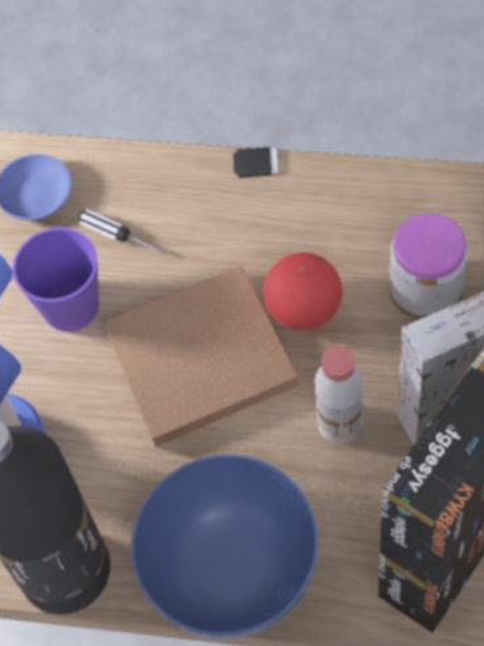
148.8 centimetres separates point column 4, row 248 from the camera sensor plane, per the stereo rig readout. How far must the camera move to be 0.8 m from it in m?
0.688 m.

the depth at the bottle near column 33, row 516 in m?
1.088 m.

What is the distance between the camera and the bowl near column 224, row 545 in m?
1.309 m.

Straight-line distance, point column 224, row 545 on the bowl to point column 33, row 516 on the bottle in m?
0.271 m.

